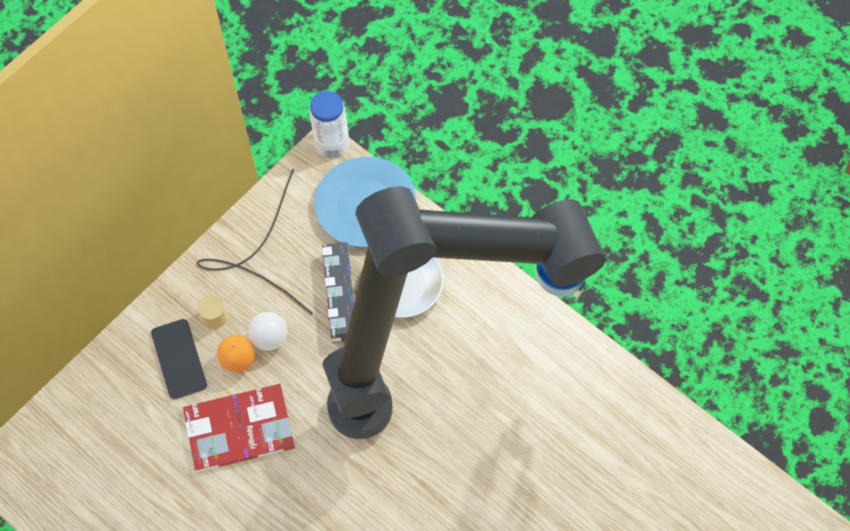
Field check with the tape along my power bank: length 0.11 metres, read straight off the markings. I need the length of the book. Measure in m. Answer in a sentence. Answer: The longest visible dimension of the book is 0.18 metres.
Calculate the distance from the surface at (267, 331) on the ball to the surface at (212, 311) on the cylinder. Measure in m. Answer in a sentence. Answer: The distance from the surface at (267, 331) on the ball to the surface at (212, 311) on the cylinder is 0.12 metres.
